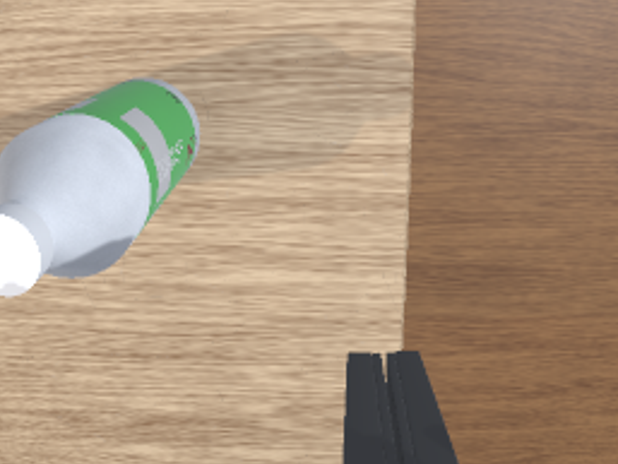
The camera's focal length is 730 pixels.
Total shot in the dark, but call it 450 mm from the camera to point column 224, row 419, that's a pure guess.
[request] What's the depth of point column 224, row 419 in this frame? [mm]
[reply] 489 mm
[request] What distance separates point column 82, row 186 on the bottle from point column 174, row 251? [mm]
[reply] 186 mm
